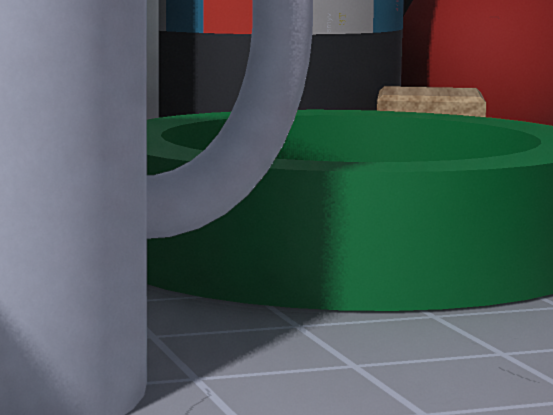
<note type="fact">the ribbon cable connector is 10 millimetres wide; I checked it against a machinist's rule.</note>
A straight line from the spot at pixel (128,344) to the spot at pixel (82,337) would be 12 millimetres long.
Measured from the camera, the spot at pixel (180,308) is 255 millimetres away.
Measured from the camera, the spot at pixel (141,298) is 200 millimetres away.
